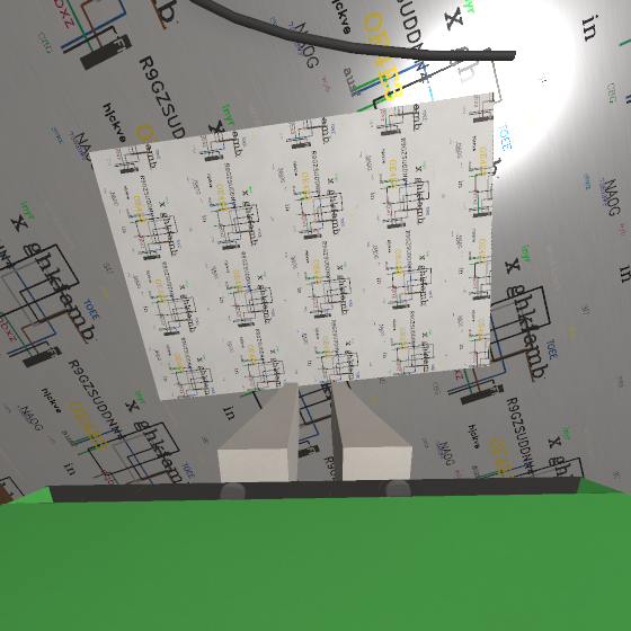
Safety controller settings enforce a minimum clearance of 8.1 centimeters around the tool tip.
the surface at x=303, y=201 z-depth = 25.4 centimeters
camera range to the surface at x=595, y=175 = 24.5 centimeters
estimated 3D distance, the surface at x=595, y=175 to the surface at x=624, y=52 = 7.7 centimeters
